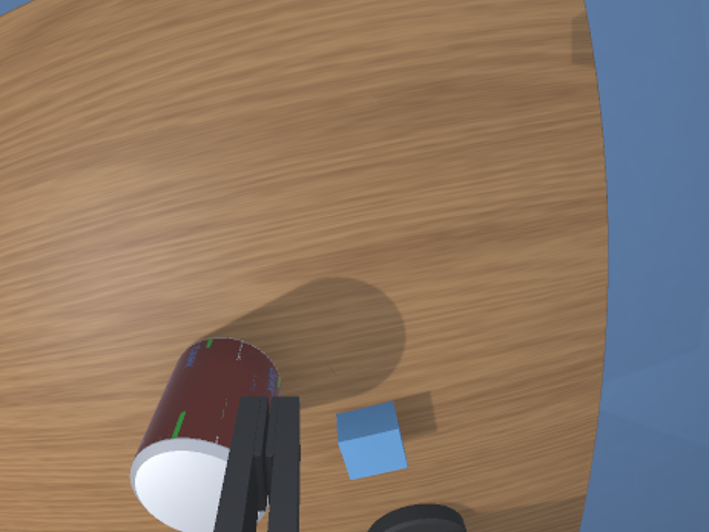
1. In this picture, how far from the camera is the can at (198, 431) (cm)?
22.4 centimeters.
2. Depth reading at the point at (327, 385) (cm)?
33.5 centimeters.
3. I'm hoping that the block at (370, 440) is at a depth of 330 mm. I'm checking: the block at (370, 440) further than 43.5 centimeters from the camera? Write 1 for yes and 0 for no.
0
